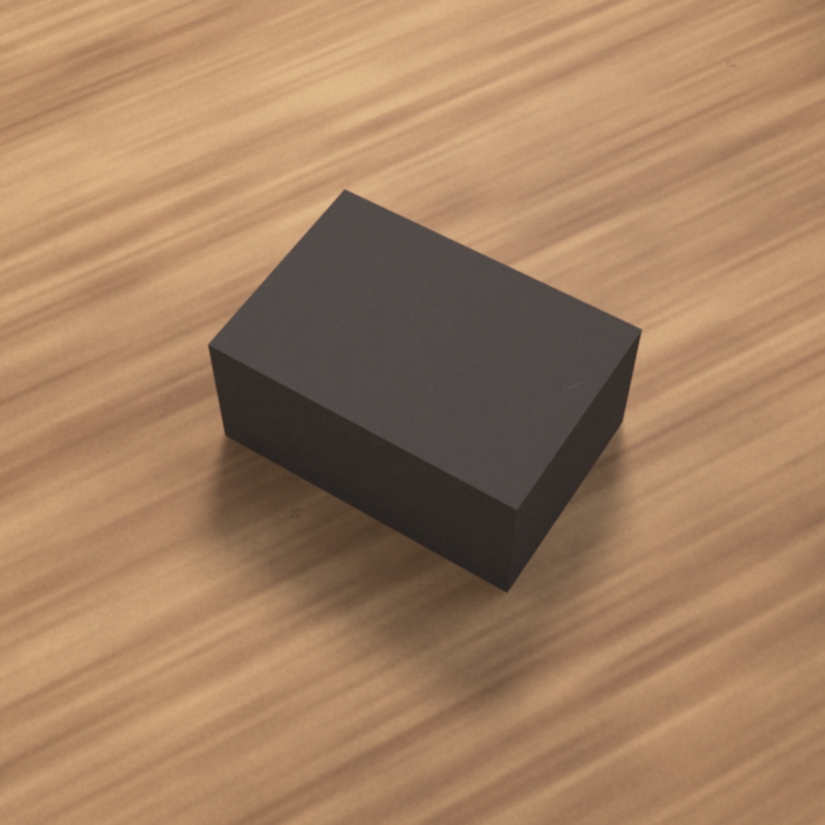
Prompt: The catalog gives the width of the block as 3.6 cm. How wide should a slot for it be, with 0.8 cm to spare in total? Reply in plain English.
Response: That would be 4.4 cm.

